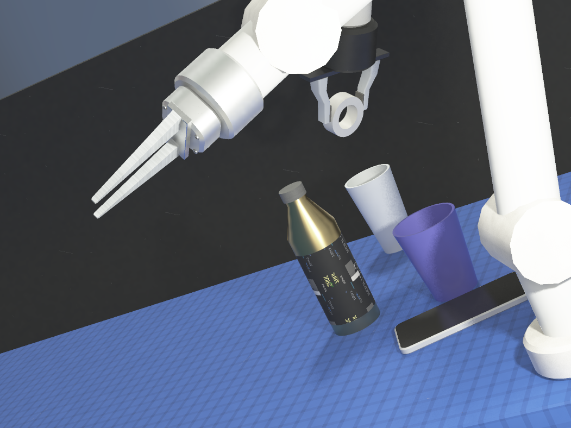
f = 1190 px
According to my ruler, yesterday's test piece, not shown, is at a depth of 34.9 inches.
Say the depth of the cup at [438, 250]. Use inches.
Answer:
Relative to the camera, the cup at [438, 250] sits at a depth of 52.6 inches.
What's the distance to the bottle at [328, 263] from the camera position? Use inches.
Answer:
The camera sees the bottle at [328, 263] at a depth of 54.4 inches.
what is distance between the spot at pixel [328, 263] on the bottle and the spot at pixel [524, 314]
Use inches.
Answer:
From the spot at pixel [328, 263] on the bottle to the spot at pixel [524, 314] it is 9.8 inches.
